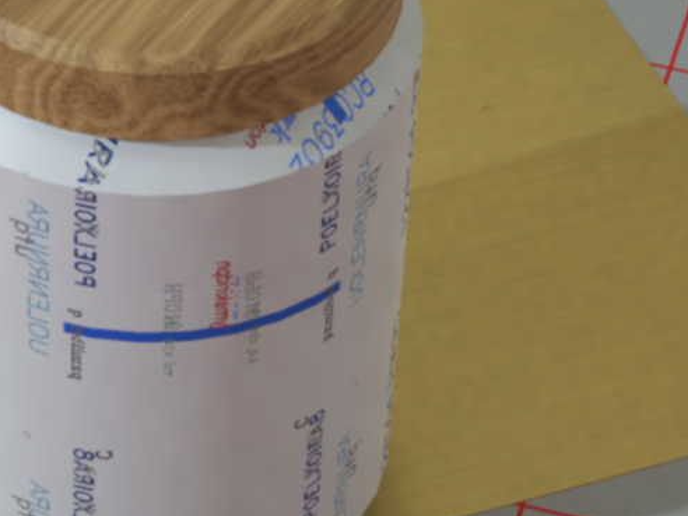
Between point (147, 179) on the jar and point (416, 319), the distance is 0.12 m.
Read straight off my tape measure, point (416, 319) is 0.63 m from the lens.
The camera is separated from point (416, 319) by 0.63 m.
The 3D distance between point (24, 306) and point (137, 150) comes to 0.03 m.
